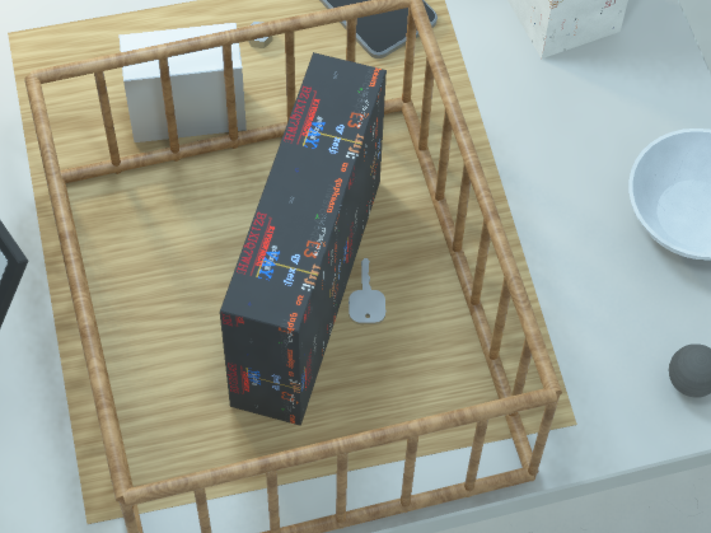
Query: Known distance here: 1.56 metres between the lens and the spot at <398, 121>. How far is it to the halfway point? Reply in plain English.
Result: That would be 0.78 metres.
